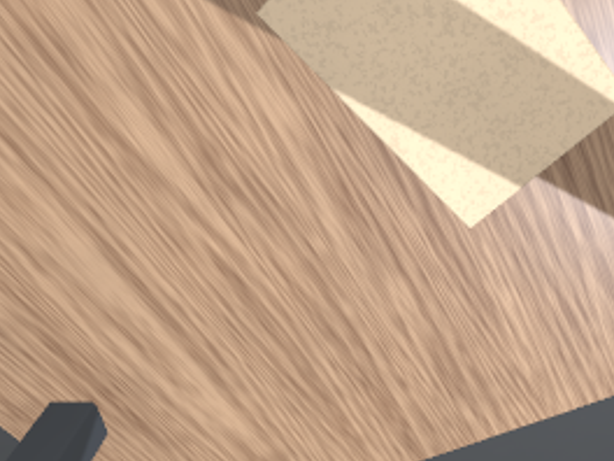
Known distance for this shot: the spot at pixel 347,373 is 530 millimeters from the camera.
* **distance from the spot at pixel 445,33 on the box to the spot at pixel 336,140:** 115 millimeters
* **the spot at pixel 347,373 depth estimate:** 530 millimeters
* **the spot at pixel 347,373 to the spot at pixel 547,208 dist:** 235 millimeters
